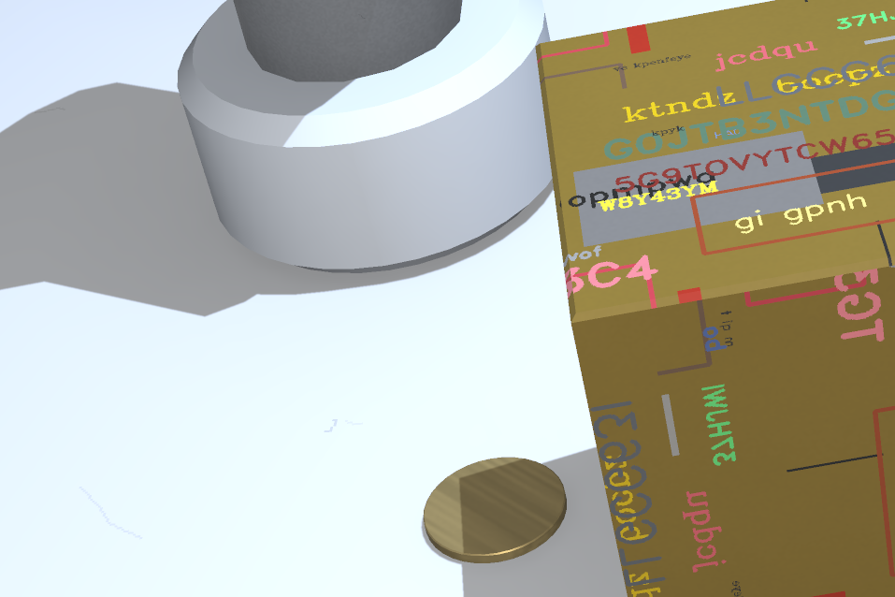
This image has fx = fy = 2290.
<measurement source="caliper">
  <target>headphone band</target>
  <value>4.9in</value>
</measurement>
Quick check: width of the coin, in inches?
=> 0.9
